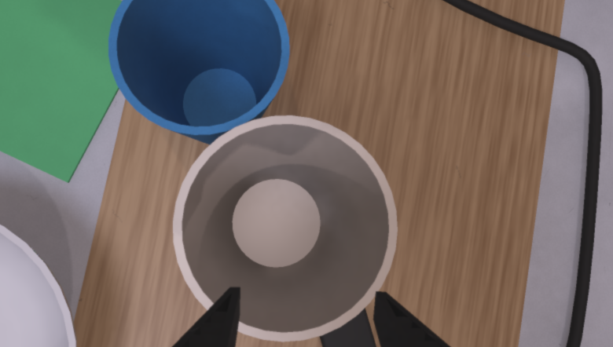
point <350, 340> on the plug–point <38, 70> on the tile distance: 22 centimeters.
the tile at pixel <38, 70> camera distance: 26 centimeters.
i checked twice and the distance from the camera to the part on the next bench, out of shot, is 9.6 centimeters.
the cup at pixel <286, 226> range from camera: 27 centimeters.
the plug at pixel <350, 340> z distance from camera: 25 centimeters.
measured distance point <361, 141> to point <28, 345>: 20 centimeters.
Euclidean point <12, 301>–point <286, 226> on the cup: 15 centimeters.
